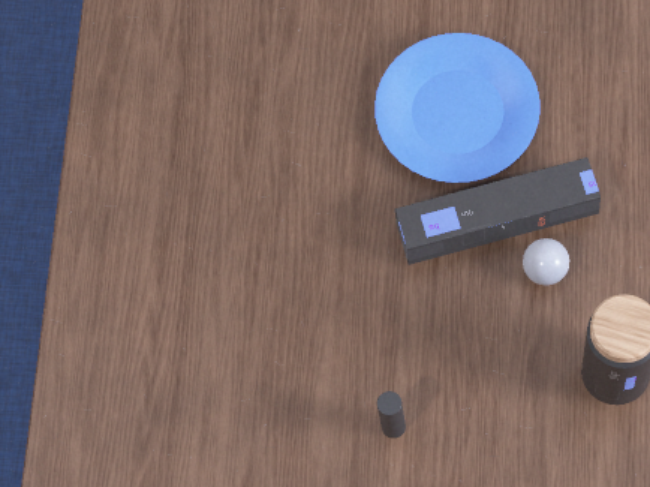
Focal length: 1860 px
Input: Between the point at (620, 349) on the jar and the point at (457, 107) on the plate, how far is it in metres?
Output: 0.35 m.
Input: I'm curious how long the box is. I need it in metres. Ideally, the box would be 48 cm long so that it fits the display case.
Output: 0.19 m.
